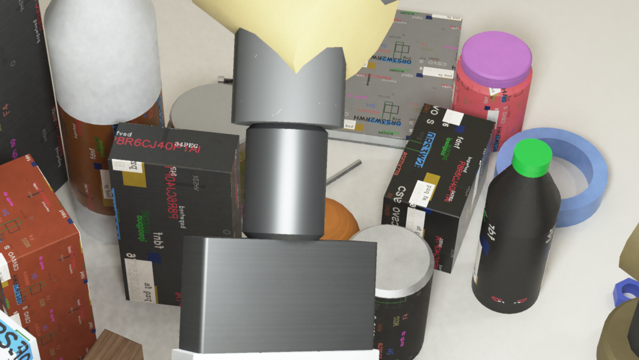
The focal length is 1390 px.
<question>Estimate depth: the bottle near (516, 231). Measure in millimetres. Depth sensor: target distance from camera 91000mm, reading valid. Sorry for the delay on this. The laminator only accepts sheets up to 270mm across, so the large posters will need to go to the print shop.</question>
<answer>I think there's been a mix-up: it looks like 1126mm, not 91000mm.</answer>
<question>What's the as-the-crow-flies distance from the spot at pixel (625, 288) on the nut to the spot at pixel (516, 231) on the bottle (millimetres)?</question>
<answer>154mm</answer>
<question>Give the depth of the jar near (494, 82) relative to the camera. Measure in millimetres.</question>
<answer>1260mm</answer>
